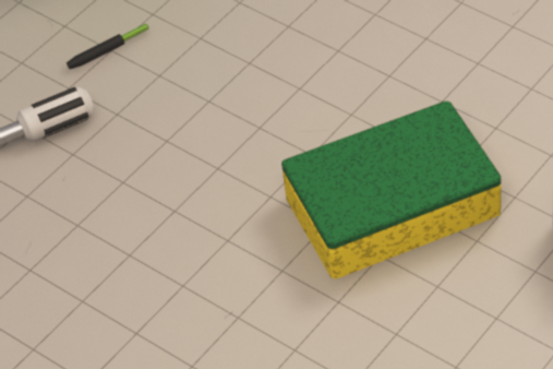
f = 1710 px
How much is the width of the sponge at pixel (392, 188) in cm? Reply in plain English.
Somewhere near 7.1 centimetres.
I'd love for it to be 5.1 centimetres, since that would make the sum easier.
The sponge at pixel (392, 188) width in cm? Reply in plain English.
The sponge at pixel (392, 188): about 7.1 centimetres.
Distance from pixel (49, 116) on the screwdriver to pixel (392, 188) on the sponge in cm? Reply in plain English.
It's about 20.6 centimetres.
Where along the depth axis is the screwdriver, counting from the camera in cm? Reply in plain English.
95.9 centimetres or so.
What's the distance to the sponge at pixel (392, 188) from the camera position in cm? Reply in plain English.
That's 90.5 centimetres.
